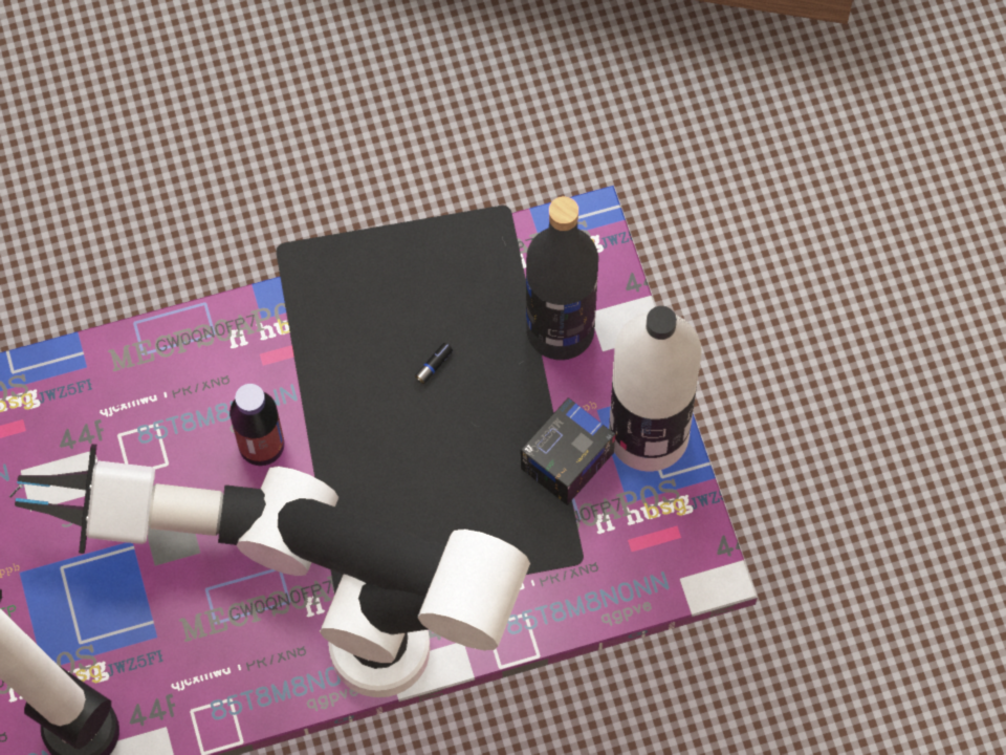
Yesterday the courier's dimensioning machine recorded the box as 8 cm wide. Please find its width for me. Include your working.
Physical size ≈ 8.0 cm (from the question)
So the width is 8.0 cm.
